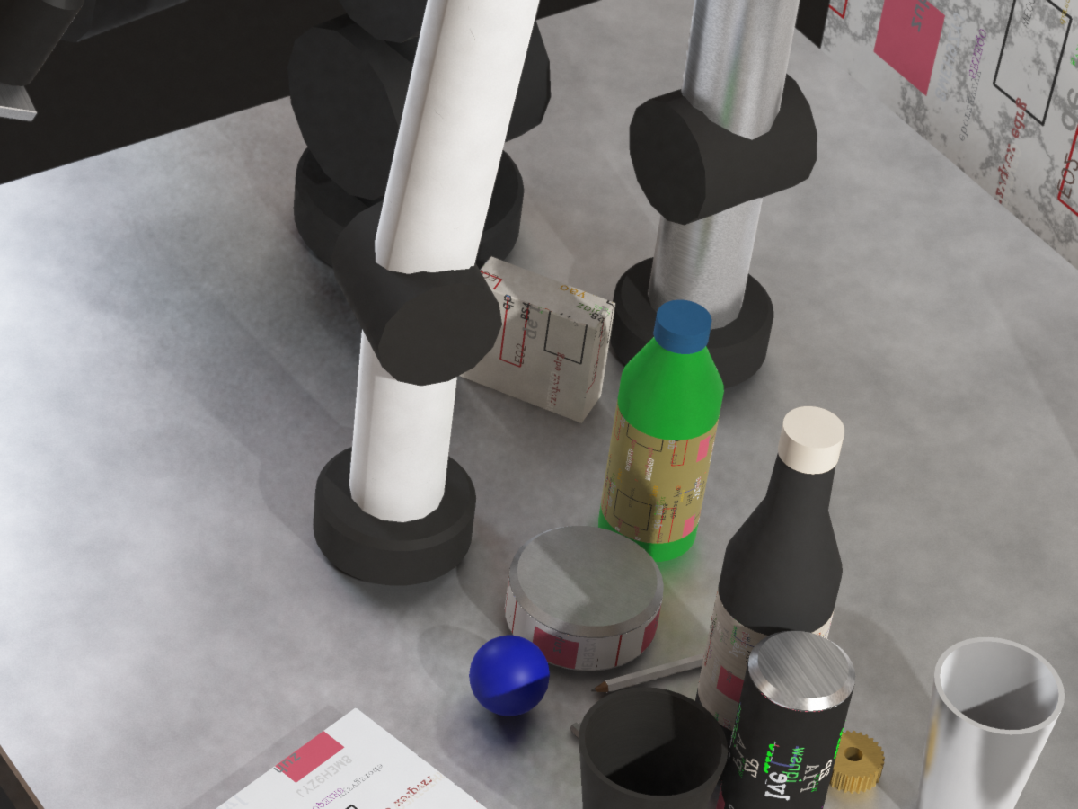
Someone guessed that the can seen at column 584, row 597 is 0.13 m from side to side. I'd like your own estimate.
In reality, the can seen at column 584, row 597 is 0.08 m wide.
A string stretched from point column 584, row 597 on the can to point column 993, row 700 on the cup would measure 0.23 m.
